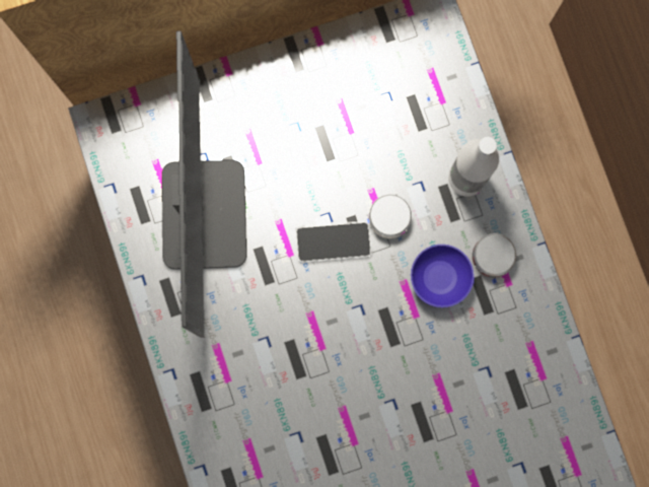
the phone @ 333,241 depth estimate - 2.36 meters
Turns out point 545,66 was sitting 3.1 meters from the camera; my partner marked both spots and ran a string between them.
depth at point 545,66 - 3.1 meters
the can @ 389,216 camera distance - 2.35 meters
